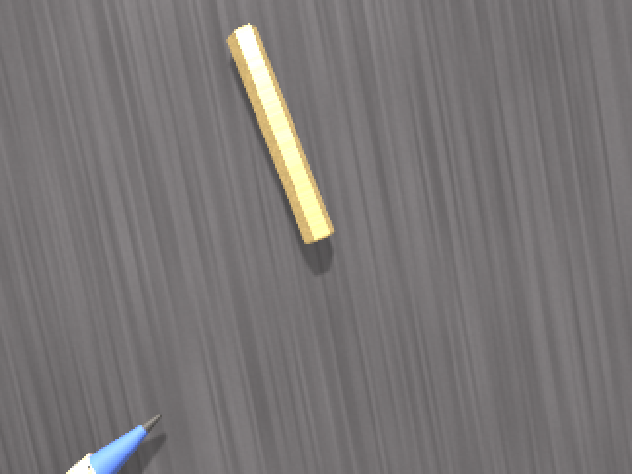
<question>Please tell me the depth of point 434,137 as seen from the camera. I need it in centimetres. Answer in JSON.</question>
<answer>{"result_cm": 12.1}</answer>
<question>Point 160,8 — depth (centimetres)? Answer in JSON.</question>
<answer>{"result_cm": 11.2}</answer>
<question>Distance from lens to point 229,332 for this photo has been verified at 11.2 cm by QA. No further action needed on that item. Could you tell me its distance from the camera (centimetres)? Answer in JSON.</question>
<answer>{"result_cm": 11.2}</answer>
